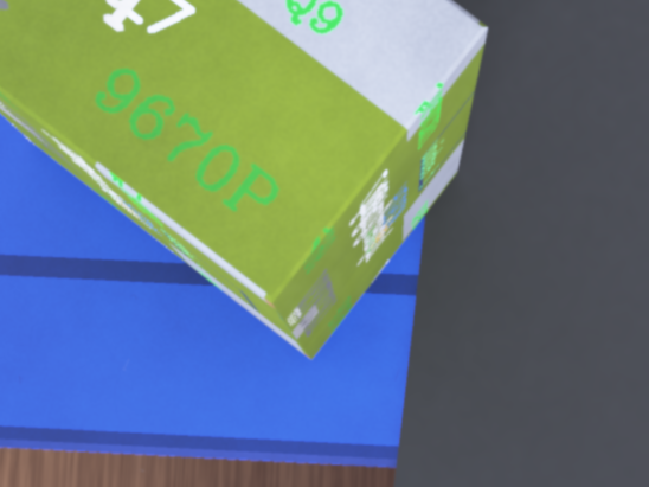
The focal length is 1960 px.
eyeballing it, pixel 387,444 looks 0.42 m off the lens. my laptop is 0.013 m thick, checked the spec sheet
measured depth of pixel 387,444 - 0.509 m
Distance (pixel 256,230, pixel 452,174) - 0.17 m
